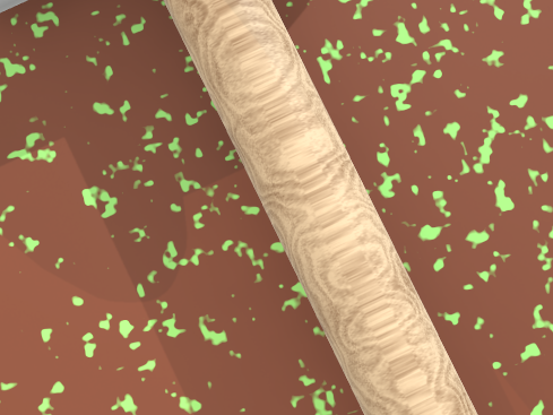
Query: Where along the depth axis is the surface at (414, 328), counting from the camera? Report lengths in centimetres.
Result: 27.4
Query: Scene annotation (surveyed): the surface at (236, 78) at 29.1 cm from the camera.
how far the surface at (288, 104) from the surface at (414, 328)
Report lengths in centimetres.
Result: 6.3
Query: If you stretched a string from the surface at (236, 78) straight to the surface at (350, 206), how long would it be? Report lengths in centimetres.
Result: 4.3
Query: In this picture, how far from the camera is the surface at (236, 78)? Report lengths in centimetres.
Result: 29.1
